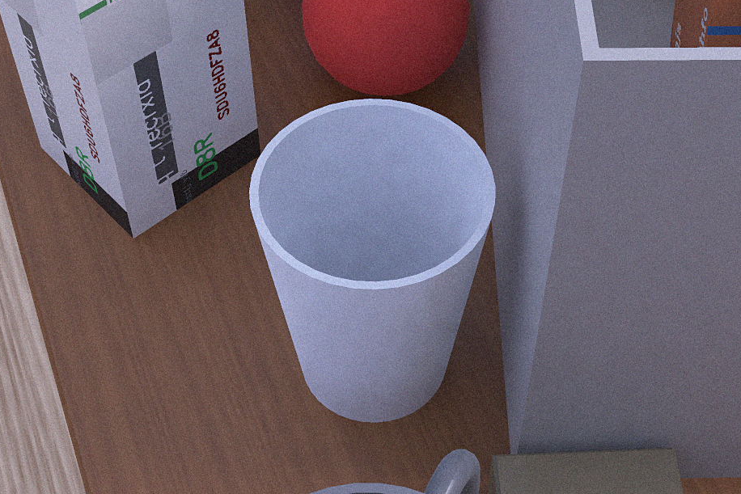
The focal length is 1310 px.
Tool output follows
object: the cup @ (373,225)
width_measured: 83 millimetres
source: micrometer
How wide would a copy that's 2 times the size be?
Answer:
166 millimetres
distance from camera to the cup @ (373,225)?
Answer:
553 millimetres
